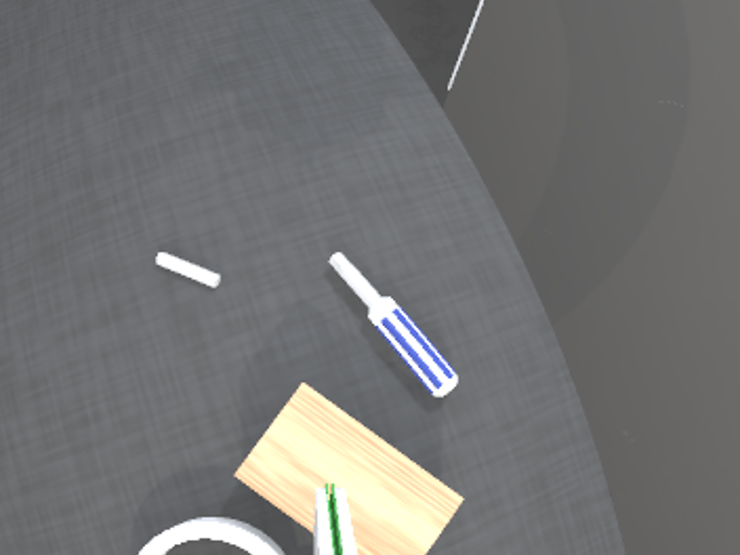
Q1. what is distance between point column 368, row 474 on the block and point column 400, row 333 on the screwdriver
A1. 8.2 cm

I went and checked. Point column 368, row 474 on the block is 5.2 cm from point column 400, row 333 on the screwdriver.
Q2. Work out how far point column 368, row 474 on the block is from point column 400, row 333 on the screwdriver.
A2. 5.2 cm

